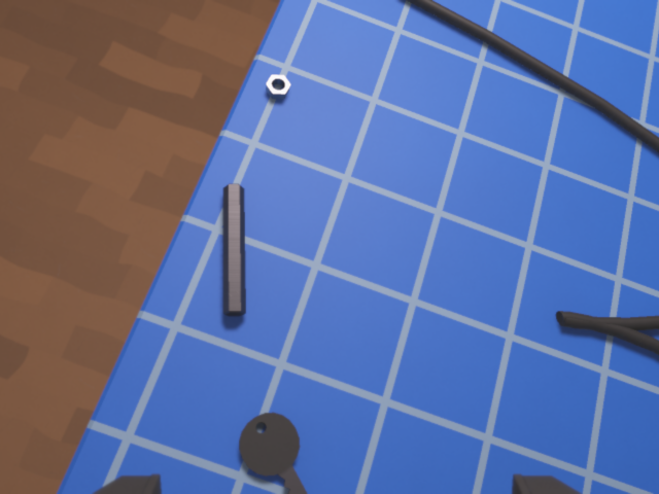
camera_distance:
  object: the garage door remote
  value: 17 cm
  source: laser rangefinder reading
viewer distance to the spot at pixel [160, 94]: 125 cm
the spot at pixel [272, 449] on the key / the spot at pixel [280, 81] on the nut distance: 16 cm
